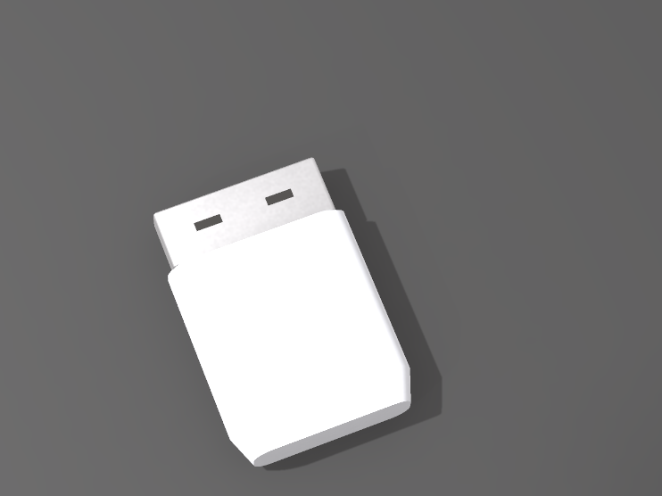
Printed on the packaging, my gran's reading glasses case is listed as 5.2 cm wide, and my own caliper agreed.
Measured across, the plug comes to 3.5 cm.
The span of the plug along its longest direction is 5.1 cm.
